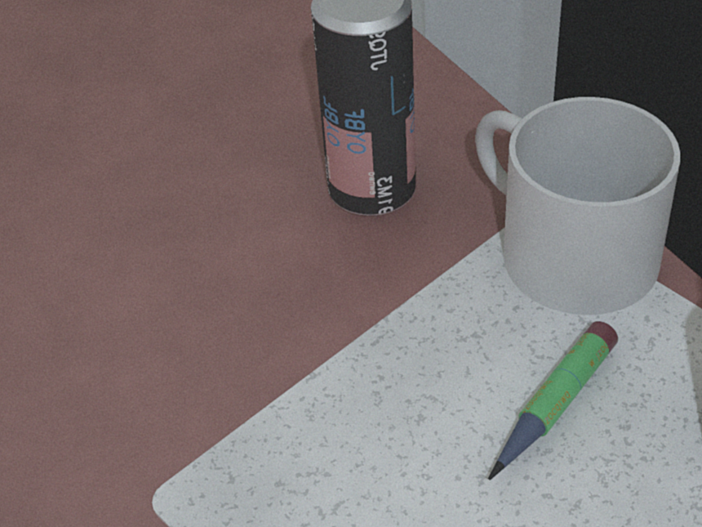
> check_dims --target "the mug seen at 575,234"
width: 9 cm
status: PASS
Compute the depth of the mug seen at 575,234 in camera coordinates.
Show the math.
True span = 9.0 cm (given)
Edge pixels: (506, 219), (674, 191)
Apparent span = √((674 - 506)² + (219 - 191)²) = 170 px
Focal length ≈ 1180 px
Depth = focal length × true span / apparent span = 1180 × 9.0 / 170 = 62.5 cm
